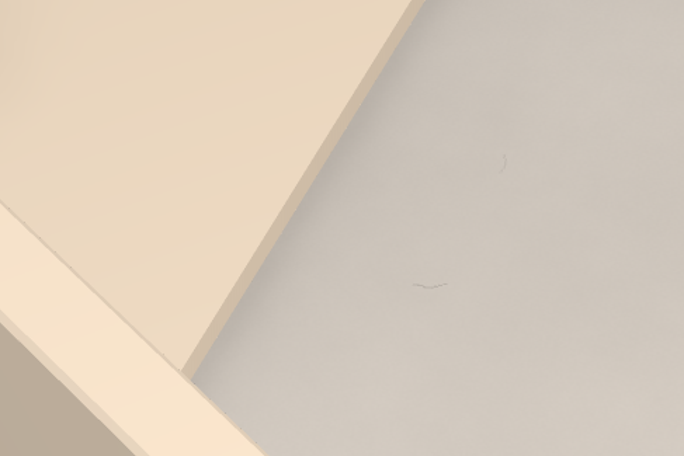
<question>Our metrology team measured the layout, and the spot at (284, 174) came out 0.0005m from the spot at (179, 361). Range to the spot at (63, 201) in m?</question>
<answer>0.932m</answer>
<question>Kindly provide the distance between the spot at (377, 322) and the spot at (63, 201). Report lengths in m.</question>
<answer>0.077m</answer>
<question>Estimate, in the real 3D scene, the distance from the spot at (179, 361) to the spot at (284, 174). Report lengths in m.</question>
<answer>That 0.0005m doesn't fit this picture. I'd estimate 0.06m.</answer>
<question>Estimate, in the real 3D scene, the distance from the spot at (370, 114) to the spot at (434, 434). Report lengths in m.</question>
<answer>0.098m</answer>
